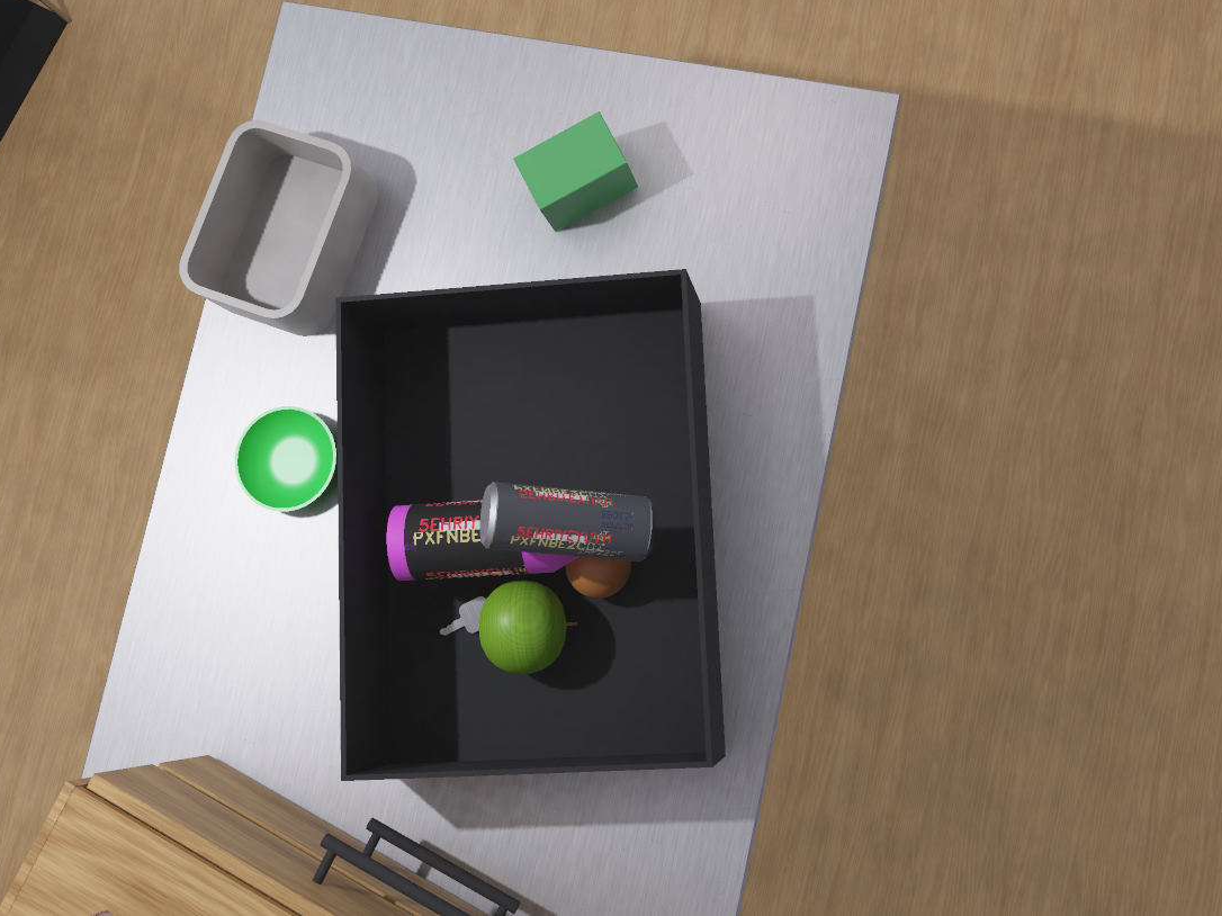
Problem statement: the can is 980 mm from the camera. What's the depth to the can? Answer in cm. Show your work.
Distance from the camera ≈ 98.0 cm (as stated)
So the depth is 98.0 cm.
